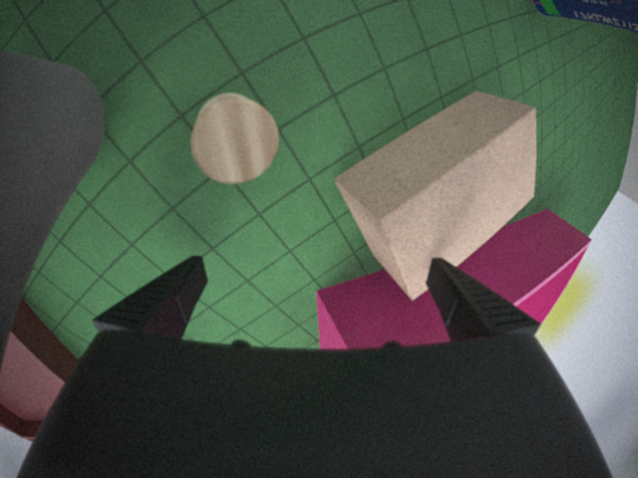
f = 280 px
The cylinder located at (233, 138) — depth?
About 7 centimeters
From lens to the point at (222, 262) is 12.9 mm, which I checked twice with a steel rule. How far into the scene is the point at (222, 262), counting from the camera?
Roughly 12.9 centimeters. The 12.9 mm figure must have the wrong number or unit.
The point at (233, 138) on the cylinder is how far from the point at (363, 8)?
About 8.1 centimeters
